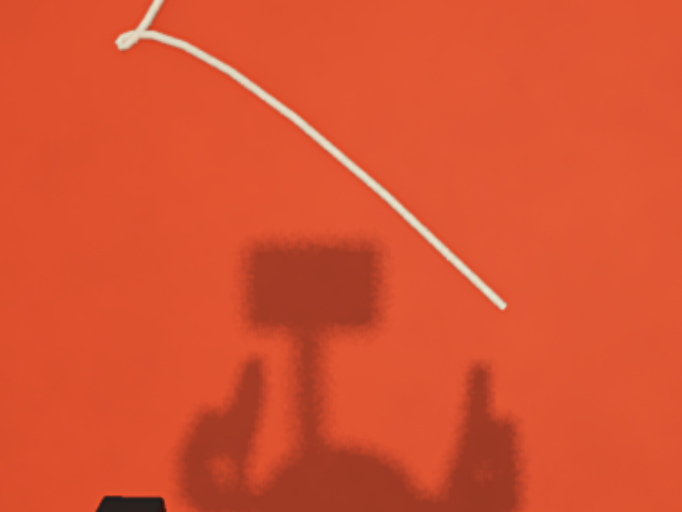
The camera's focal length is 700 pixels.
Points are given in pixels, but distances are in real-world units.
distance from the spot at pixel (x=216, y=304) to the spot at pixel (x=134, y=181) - 79 mm
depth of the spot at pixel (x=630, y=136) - 346 mm
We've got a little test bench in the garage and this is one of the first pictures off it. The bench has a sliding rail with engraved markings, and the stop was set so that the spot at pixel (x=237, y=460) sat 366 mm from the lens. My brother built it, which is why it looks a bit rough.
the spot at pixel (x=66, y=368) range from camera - 381 mm
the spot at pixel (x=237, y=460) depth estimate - 366 mm
